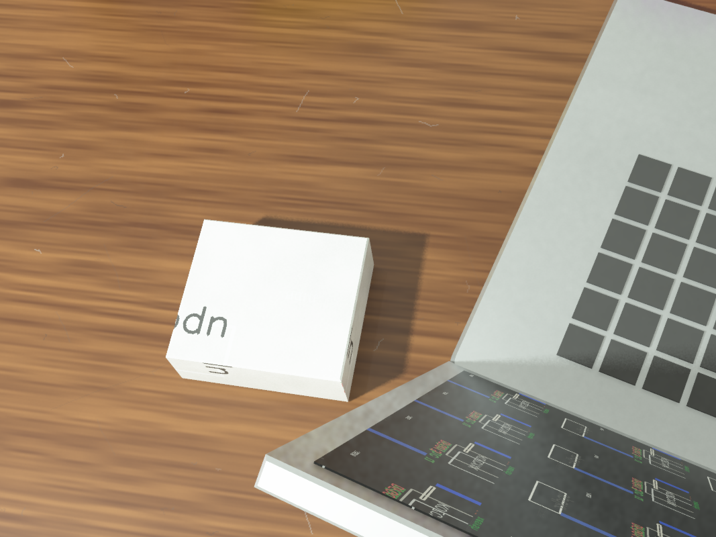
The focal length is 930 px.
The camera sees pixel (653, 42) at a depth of 473 millimetres.
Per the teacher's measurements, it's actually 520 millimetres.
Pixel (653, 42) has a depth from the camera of 520 millimetres.
